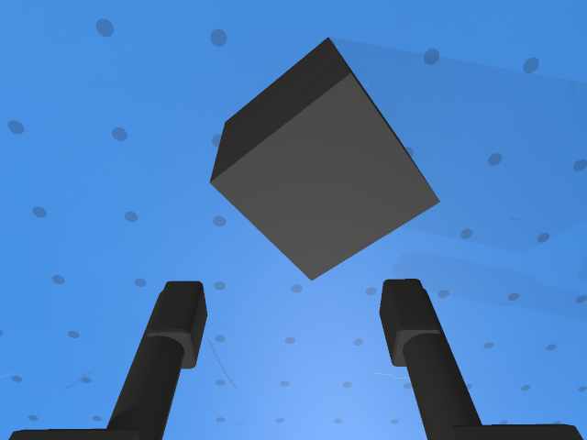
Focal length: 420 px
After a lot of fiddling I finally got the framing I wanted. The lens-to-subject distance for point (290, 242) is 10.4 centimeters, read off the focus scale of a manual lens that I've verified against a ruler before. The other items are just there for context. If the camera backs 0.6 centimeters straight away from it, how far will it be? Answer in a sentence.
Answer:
That would be 11 centimeters.
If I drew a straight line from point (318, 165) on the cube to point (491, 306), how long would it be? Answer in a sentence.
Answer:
As the crow flies, point (318, 165) on the cube to point (491, 306) is 12 centimeters.
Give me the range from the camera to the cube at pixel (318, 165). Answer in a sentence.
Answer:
The range from the camera to the cube at pixel (318, 165) is 9.3 centimeters.
